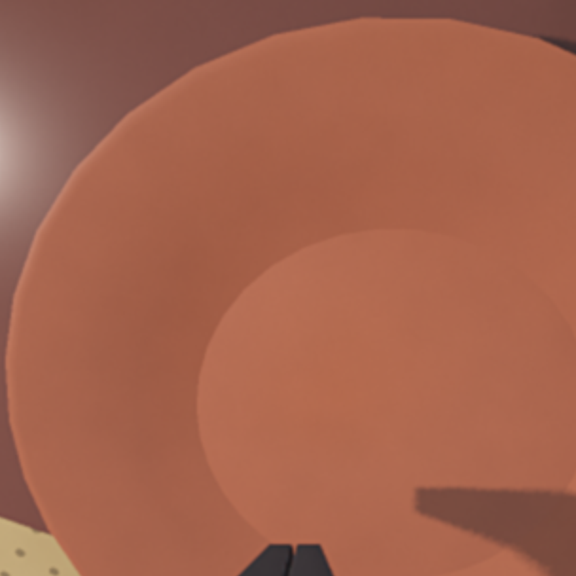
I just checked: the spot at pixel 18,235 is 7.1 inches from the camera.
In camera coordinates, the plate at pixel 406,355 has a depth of 6.4 inches.
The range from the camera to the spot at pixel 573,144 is 5 inches.
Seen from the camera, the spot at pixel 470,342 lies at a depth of 6.2 inches.
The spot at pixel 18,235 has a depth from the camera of 7.1 inches.
